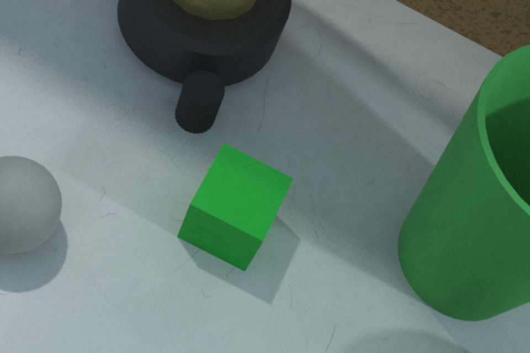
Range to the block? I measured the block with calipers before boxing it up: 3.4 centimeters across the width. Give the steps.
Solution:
Actual span = 3.4 cm (your figure)
Endpoints: (198, 188), (270, 225)
Span in pixels = √((270 − 198)² + (225 − 188)²) = 81 px
Focal length ≈ 880 px
Depth = focal length × actual span / span in pixels = 880 × 3.4 / 81 = 36.9 cm
